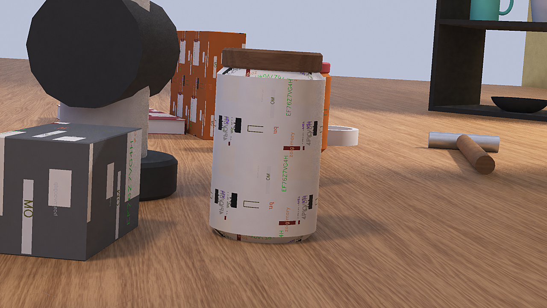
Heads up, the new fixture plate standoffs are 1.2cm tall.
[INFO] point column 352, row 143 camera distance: 145.8cm.
